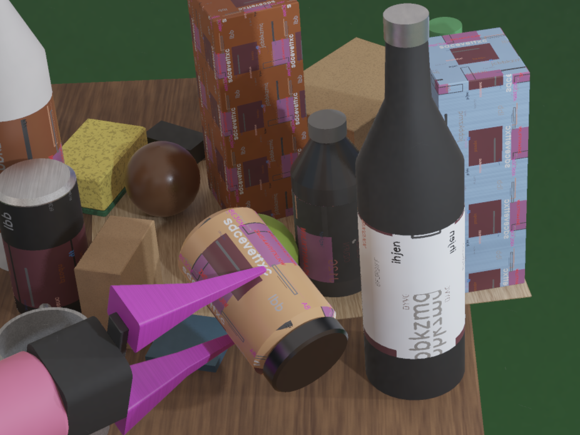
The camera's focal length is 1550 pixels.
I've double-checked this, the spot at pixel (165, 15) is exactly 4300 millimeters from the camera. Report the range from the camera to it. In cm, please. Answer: 430 centimeters.
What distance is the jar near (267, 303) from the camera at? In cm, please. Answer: 117.2 centimeters.
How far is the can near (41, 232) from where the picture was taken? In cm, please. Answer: 138 centimeters.
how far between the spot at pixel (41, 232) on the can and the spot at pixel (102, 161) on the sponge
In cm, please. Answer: 22 centimeters.
